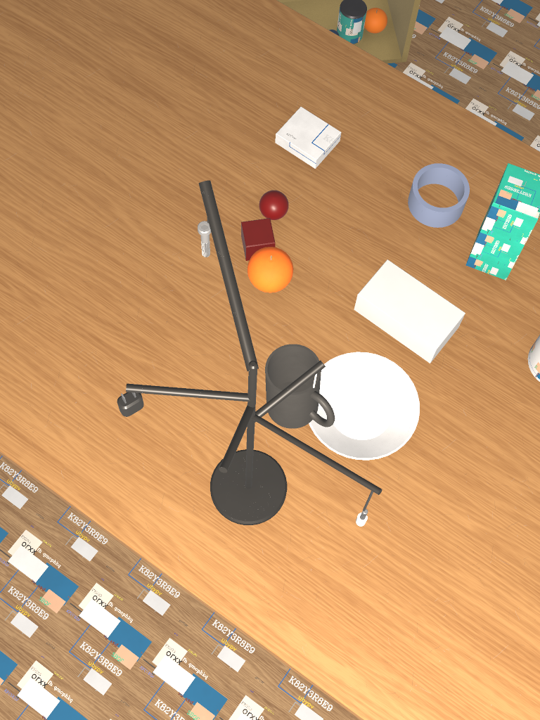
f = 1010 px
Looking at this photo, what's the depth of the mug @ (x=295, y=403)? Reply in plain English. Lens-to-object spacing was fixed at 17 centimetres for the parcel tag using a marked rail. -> I'd say 127.1 centimetres.
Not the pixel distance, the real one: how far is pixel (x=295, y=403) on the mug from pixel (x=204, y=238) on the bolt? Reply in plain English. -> It's about 26.4 centimetres.
